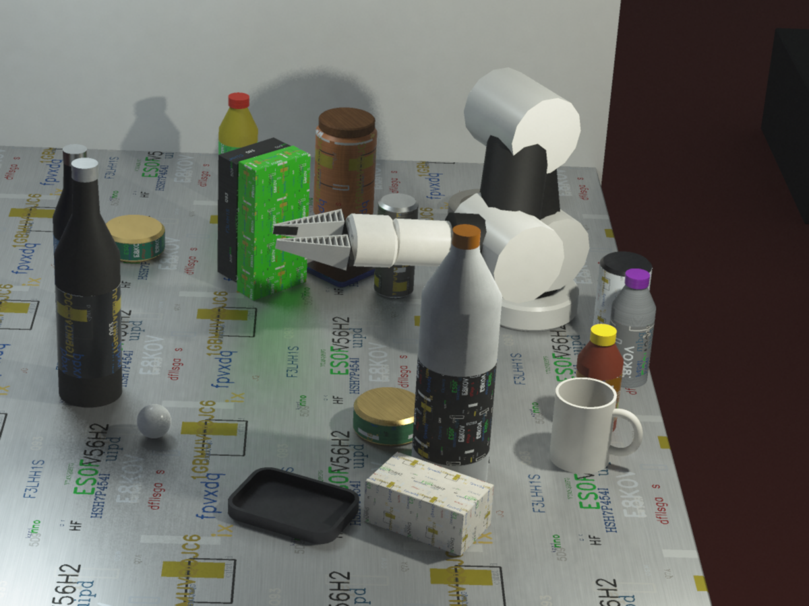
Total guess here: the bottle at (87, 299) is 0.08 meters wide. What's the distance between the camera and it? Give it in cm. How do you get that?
True size: about 7.5 cm
Endpoints: (54, 283), (120, 281)
Apparent size = sqrt((120 - 54)^2 + (283 - 281)^2) = 66 px
Focal length: about 2020 px
Distance from the camera = focal length * true size / apparent size = 2020 * 7.5 / 66 = 229.5 cm
